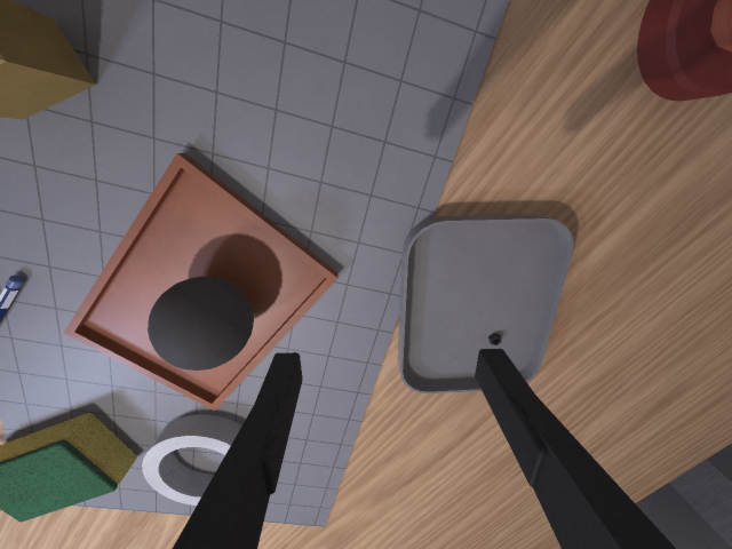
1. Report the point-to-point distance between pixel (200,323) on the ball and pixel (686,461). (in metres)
0.59
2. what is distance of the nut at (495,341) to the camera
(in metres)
0.28
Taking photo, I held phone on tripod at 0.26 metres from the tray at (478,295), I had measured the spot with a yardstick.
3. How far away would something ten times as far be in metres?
2.6
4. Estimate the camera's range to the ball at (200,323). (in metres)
0.19
